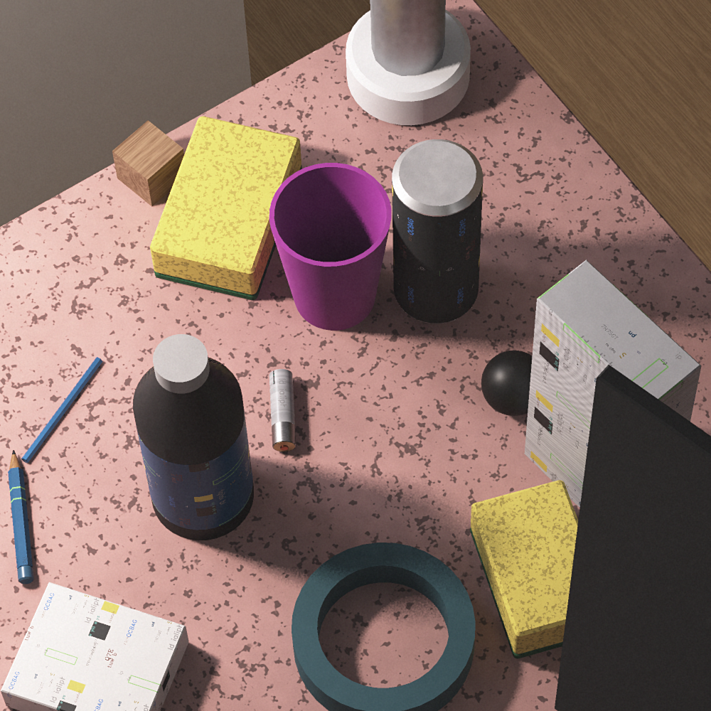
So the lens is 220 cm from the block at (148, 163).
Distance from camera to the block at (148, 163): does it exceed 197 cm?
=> yep
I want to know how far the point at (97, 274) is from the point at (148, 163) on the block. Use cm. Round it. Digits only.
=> 10
